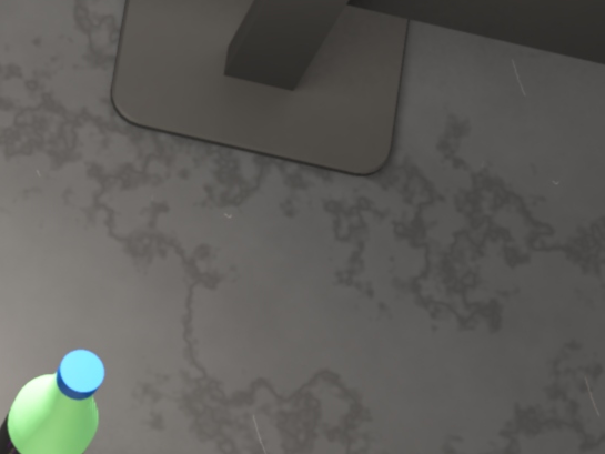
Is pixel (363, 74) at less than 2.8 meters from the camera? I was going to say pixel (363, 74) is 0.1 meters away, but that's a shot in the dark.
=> No.
